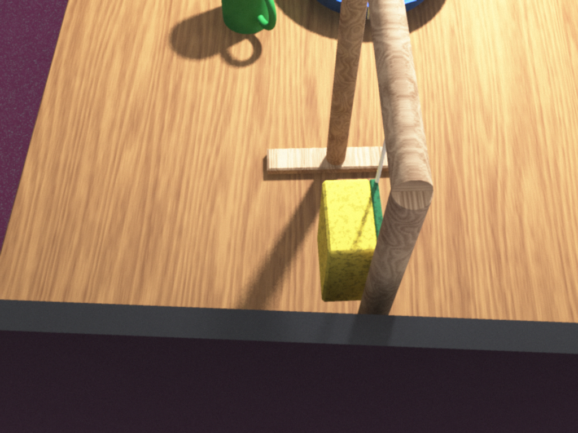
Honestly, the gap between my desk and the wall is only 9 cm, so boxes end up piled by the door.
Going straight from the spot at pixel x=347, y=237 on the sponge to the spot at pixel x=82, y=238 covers 39.9 cm.
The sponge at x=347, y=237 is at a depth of 47.2 cm.
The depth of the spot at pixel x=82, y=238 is 76.6 cm.
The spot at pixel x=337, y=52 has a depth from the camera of 64.6 cm.
